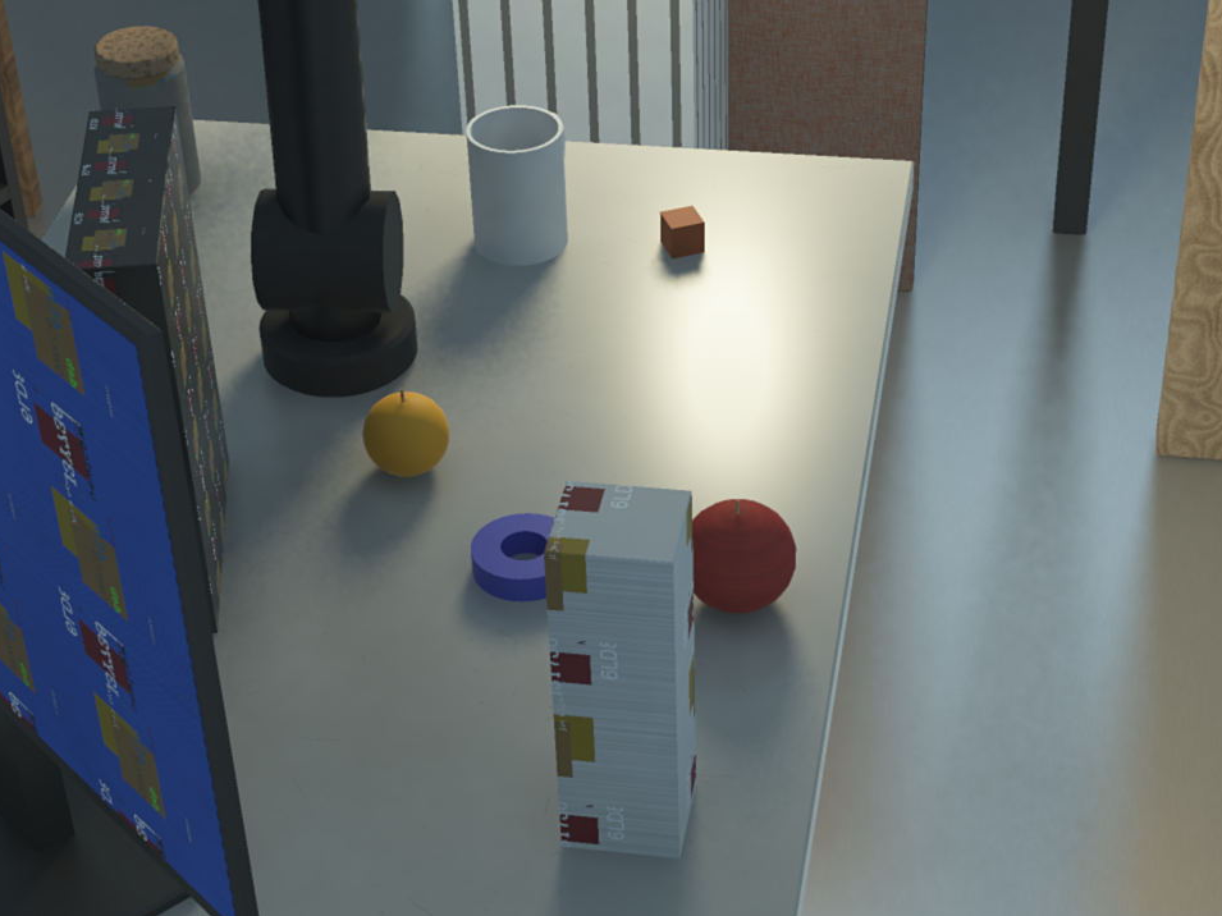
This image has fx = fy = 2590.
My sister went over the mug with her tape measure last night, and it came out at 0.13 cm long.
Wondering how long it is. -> I think there's been a mix-up: it looks like 0.13 m, not 0.13 cm.
